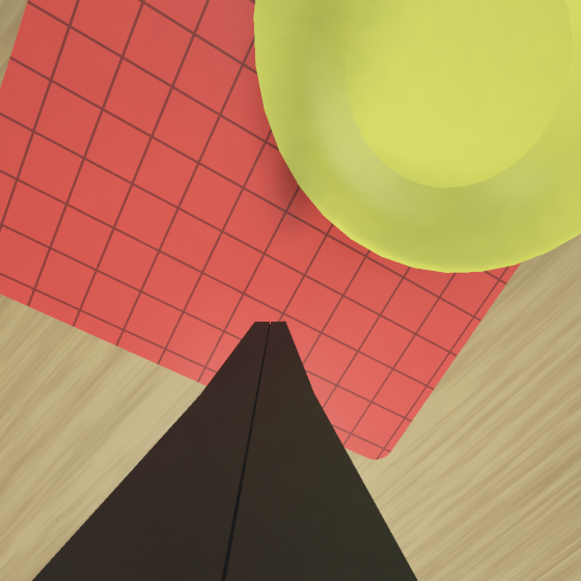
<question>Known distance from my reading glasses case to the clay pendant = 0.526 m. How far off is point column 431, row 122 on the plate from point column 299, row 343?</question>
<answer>I get 0.136 m.</answer>
